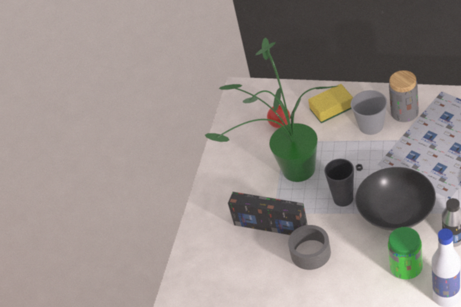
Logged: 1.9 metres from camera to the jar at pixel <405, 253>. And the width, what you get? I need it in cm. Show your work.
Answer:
Depth = 190.0 cm (from the question)
Opposite edges: (388, 254), (422, 252)
Apparent span = √((422 − 388)² + (254 − 252)²) = 34 px
Focal length ≈ 980 px
Real span = depth × apparent span / focal length = 190.0 × 34 / 980 = 6.6 cm
